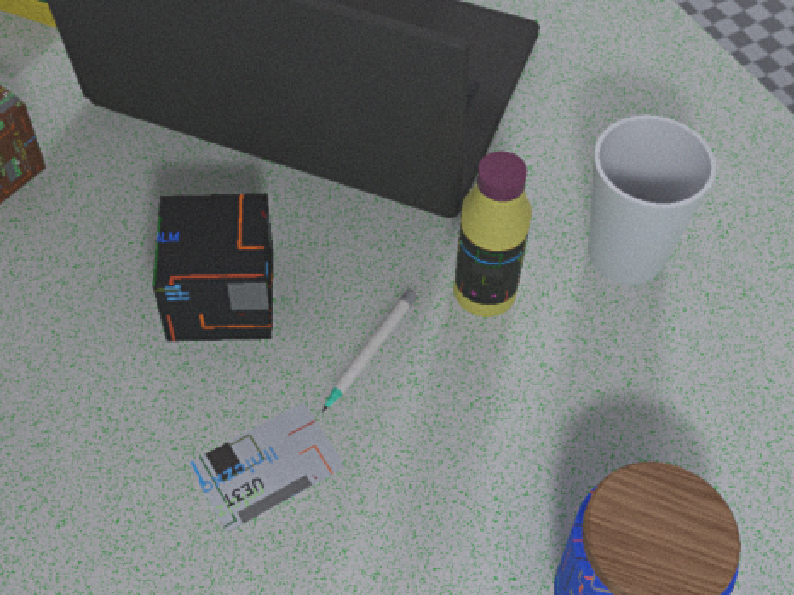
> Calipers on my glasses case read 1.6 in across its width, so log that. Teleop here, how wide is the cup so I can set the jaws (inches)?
2.7
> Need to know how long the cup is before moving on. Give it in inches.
4.6
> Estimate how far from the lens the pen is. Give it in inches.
31.9
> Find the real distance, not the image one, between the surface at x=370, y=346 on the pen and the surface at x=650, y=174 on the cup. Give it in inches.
9
